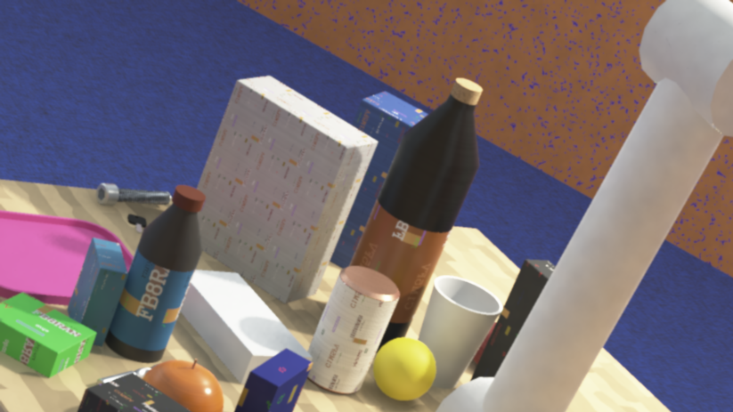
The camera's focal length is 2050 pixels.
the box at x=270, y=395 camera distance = 1.92 m.
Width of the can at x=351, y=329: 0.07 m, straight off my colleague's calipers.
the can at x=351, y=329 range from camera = 2.27 m.
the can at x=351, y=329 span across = 0.07 m.
